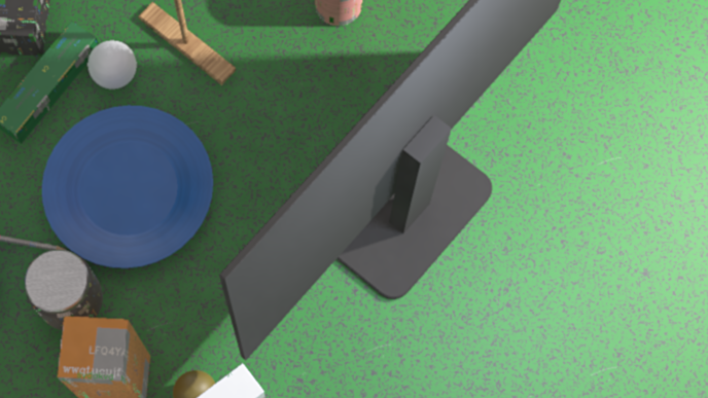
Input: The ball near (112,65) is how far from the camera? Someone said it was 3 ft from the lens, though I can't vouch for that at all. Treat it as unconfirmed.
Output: ~5.5 ft
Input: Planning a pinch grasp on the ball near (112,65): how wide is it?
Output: ~0.2 ft
